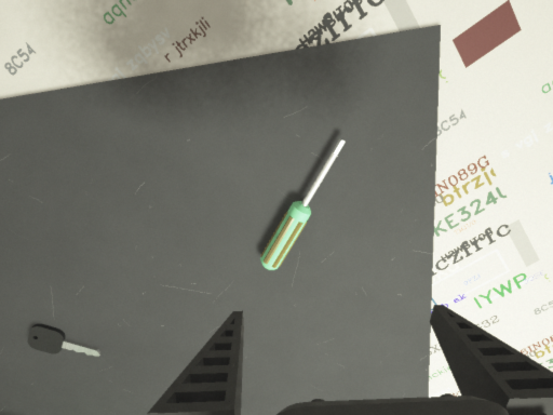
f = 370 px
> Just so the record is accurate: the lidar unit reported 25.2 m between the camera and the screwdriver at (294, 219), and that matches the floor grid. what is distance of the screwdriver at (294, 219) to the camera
About 25.2 cm, going by the photo. Is 25.2 m a typo?
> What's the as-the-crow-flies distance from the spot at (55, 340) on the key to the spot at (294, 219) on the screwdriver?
23.2 cm
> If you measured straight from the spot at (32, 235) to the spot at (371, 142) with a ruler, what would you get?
25.1 cm
